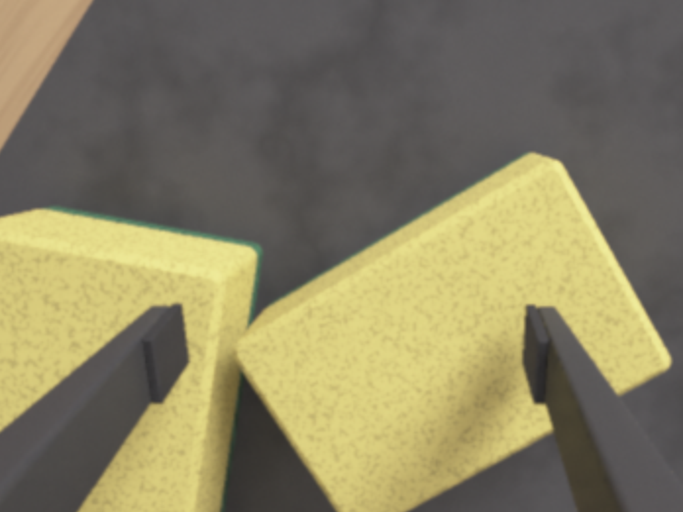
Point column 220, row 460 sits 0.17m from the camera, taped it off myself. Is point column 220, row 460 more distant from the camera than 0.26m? No.
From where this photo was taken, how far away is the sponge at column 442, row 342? ~0.136m.
